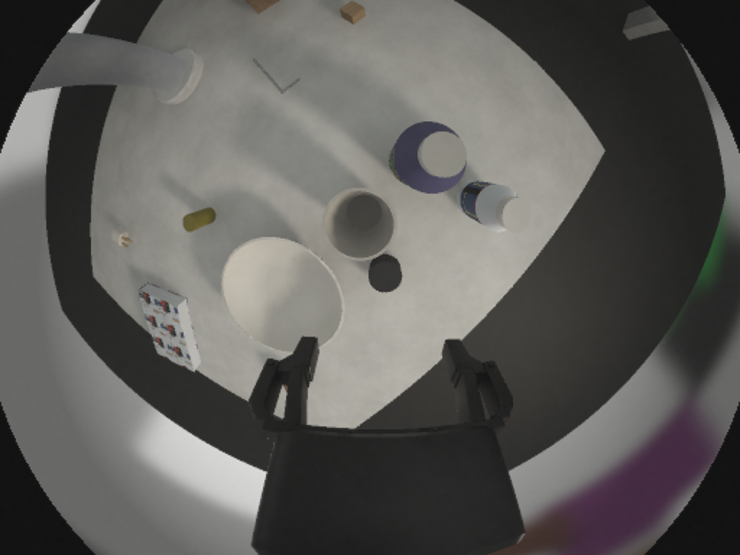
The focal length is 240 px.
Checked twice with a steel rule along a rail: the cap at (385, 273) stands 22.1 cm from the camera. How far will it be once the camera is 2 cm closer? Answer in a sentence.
It works out to 20.1 cm.

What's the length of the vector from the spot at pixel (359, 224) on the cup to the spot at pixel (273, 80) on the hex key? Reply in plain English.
Straight-line distance, the spot at pixel (359, 224) on the cup to the spot at pixel (273, 80) on the hex key: 16.9 cm.

